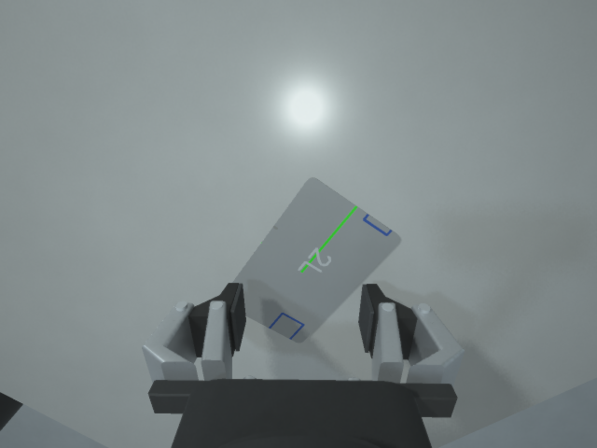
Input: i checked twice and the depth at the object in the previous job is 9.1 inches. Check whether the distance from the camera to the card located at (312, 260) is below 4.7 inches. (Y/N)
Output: N.
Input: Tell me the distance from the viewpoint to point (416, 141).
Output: About 5.1 inches.
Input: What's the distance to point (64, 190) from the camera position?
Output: About 5.6 inches.
